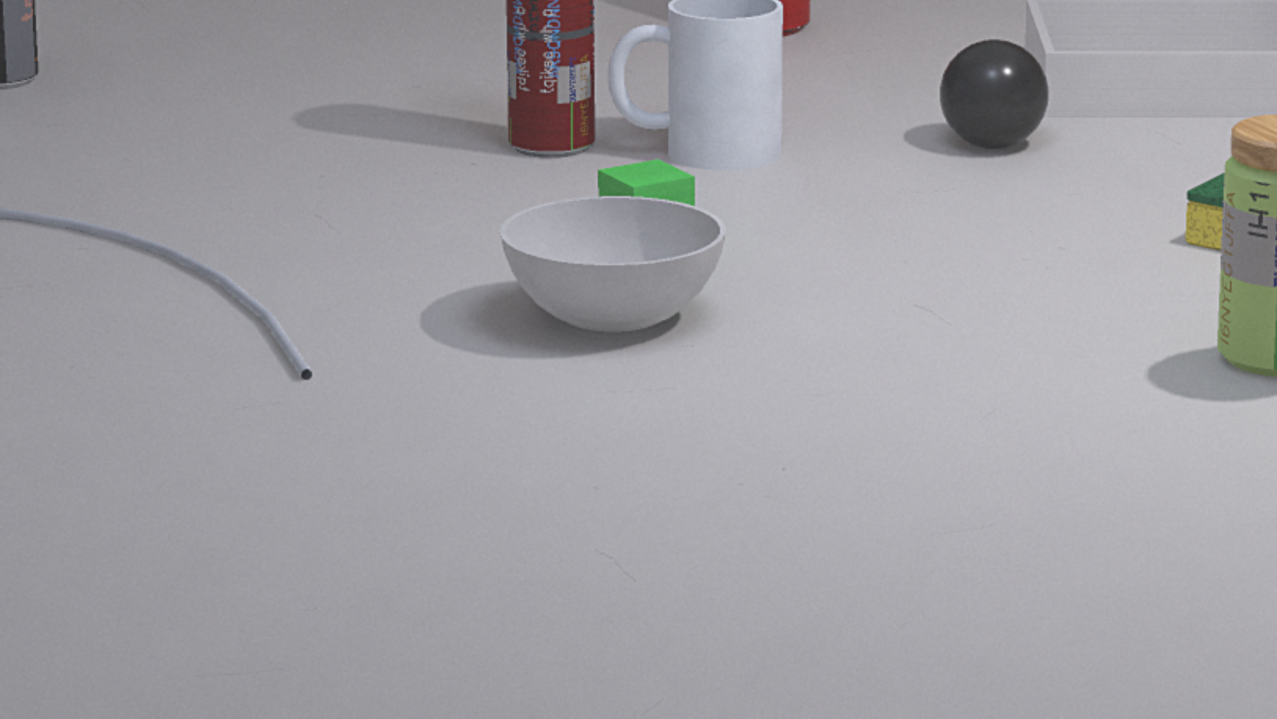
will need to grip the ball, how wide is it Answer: around 0.06 meters
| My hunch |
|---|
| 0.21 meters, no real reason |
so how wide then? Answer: around 0.06 meters
